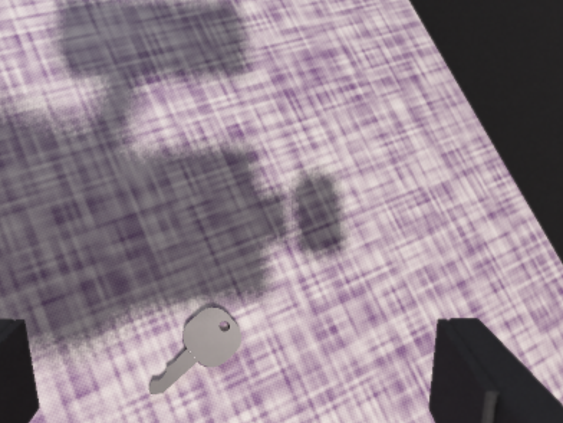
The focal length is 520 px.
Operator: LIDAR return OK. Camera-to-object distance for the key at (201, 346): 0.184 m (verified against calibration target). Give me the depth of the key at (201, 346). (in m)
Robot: 0.184
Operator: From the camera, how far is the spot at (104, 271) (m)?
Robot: 0.188
